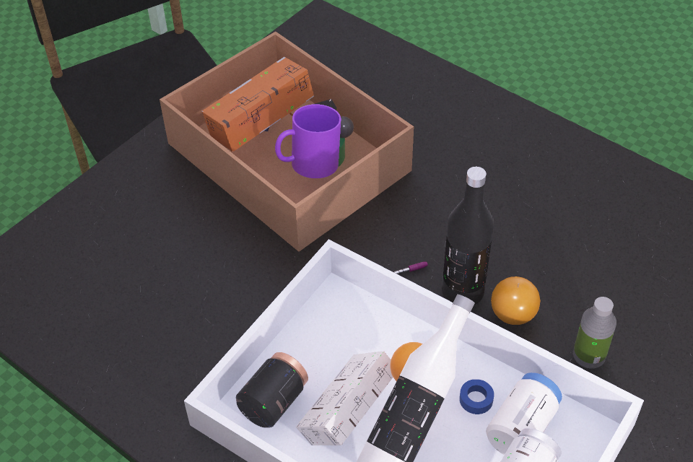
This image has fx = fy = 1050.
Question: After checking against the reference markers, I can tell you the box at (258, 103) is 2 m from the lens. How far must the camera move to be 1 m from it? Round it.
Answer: 1 m

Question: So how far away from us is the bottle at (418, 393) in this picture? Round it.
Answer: 1.6 m

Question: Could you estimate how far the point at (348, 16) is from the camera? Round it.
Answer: 2.4 m

